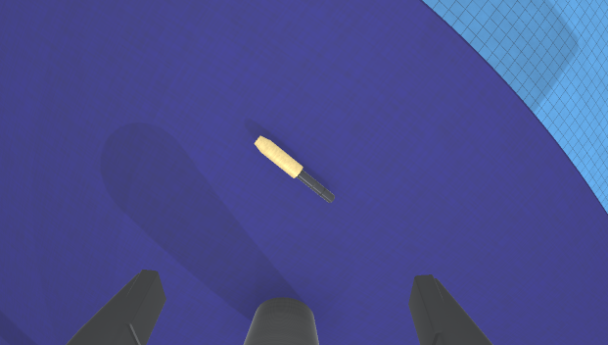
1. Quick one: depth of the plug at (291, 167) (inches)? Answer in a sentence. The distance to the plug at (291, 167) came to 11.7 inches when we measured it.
The depth is 11.7 inches.
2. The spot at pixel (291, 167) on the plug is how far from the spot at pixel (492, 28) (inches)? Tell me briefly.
Straight line: 49.5 inches.
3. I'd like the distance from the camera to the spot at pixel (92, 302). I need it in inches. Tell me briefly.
15.1 inches from the camera.
